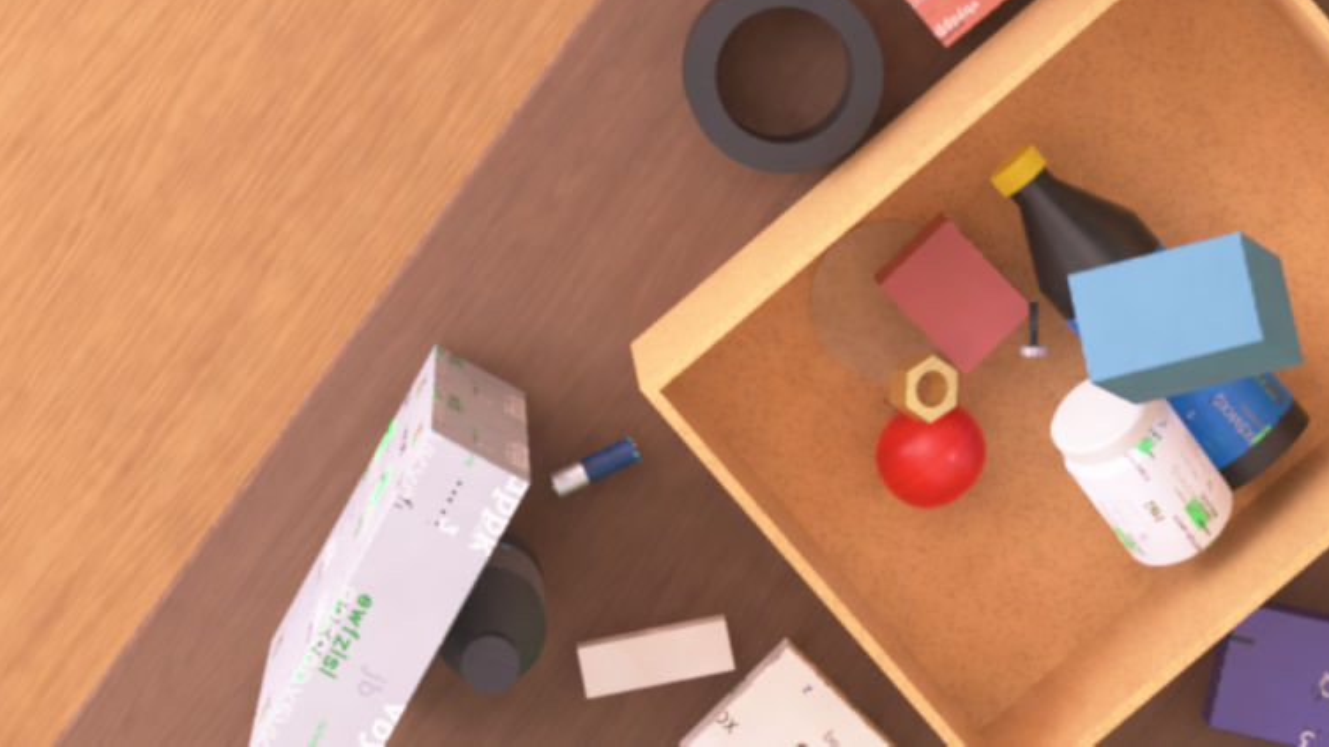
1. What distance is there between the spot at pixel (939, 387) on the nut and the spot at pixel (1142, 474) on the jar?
0.13 metres
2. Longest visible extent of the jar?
0.11 metres
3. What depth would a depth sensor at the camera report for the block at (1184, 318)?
2.6 metres
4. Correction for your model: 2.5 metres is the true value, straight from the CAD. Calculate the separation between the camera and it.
2.5 metres
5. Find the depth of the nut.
2.65 metres
